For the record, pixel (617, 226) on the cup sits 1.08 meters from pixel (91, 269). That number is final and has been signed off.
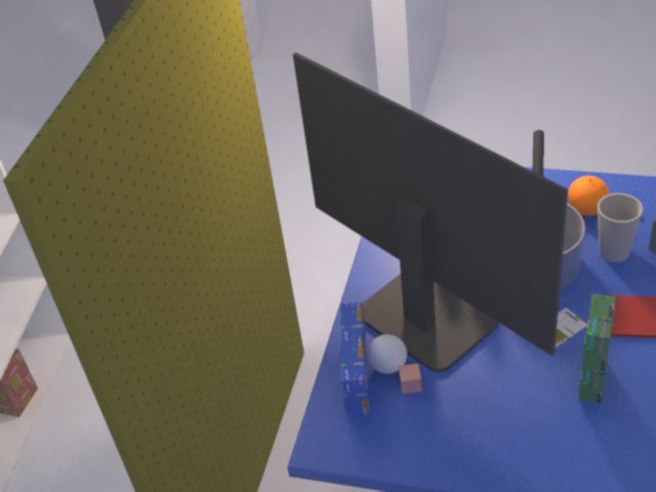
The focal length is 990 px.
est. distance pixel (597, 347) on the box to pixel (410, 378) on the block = 0.36 meters
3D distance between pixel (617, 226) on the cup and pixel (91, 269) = 1.08 meters
